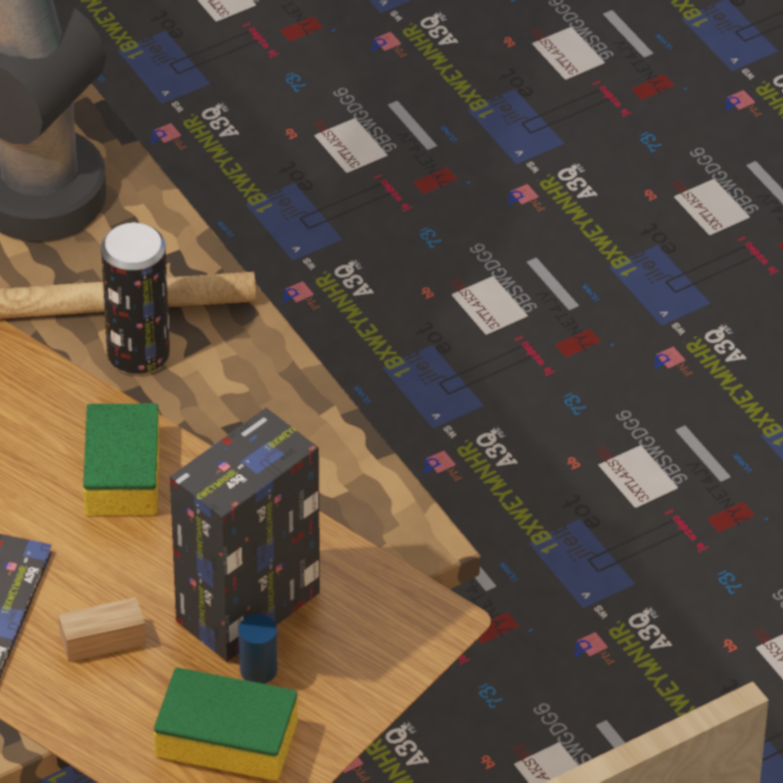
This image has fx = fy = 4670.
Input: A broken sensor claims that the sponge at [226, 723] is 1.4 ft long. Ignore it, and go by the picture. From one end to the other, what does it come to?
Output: Roughly 0.3 ft at its longest.
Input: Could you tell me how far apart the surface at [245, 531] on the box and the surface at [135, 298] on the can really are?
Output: 1 ft or so.
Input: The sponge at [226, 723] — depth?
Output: Estimated at 11.8 ft.
